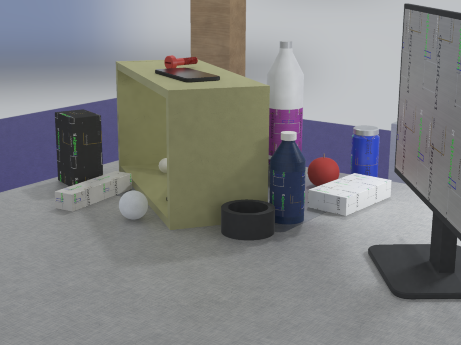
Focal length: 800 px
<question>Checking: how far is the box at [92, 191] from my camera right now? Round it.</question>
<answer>I'd estimate 1.7 metres.</answer>
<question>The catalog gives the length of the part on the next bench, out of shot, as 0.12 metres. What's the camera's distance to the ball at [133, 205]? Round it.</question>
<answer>1.5 metres from the camera.</answer>
